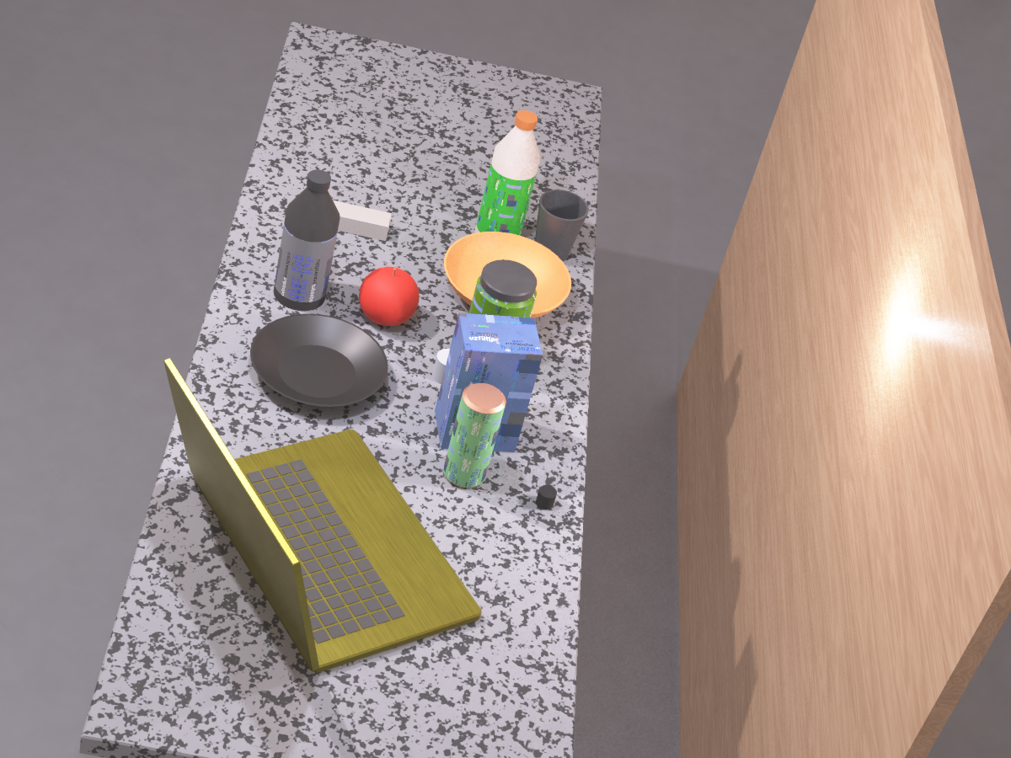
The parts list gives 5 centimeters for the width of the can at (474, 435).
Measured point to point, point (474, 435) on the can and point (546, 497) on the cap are 13 centimeters apart.
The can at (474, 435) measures 5 centimeters across.
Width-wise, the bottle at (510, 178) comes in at 6 centimeters.
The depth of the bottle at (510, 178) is 257 centimeters.
